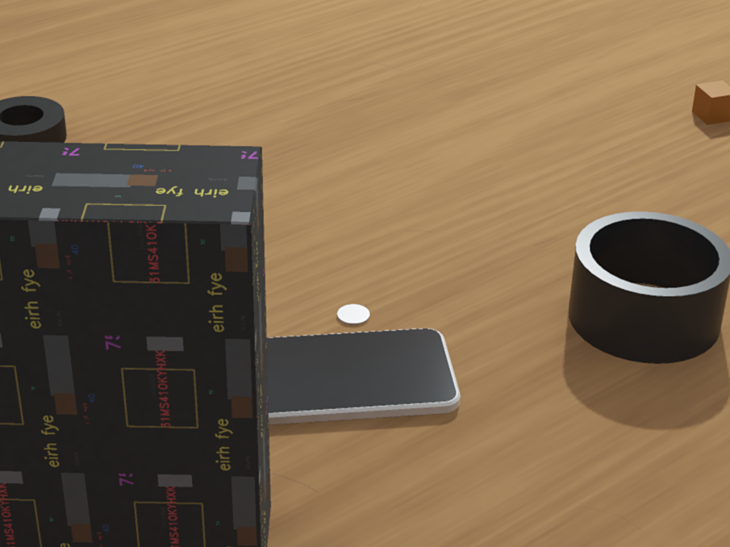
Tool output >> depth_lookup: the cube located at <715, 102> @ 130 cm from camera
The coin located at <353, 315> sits 105 cm from the camera.
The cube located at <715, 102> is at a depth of 130 cm.
